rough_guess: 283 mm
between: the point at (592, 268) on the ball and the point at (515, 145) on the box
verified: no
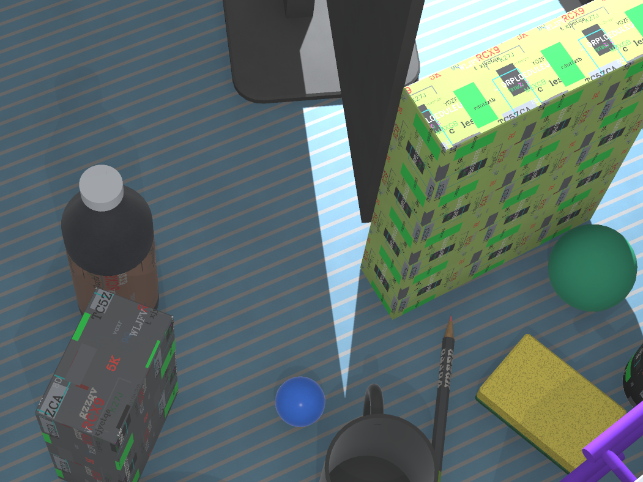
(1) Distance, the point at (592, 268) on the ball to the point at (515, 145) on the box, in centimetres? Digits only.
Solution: 20.6
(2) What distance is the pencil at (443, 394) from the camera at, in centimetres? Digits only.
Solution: 113.7
